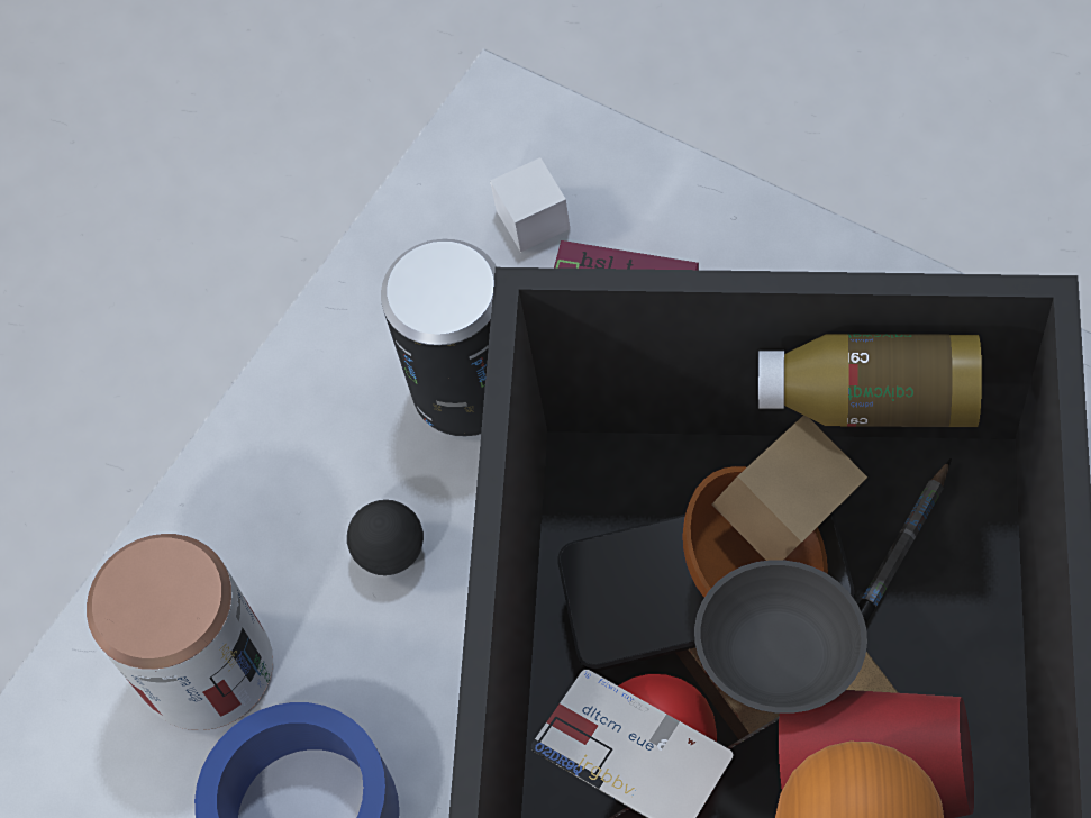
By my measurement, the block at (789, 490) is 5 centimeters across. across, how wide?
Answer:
5 centimeters.
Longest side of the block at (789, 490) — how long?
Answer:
7 centimeters.
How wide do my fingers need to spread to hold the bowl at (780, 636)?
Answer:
9 centimeters.
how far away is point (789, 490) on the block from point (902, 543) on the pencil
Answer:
14 centimeters.
